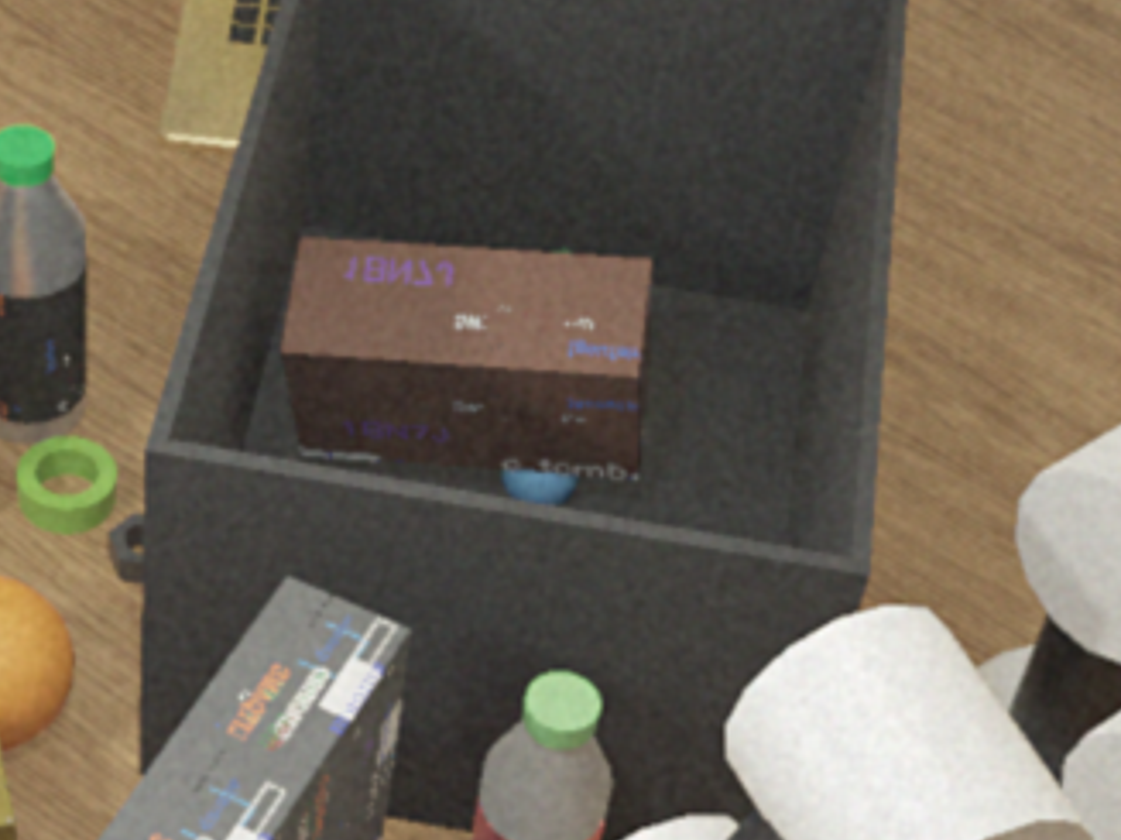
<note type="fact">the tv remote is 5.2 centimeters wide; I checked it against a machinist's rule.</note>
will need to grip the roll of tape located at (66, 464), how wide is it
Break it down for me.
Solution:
Distance from the camera ≈ 140.7 cm
Edge pixels: (18, 485), (114, 485)
Apparent size = 114 − 18 = 96 px
Focal length ≈ 2810 px
Real size = distance from the camera × apparent size / focal length = 140.7 × 96 / 2810 = 4.8 cm
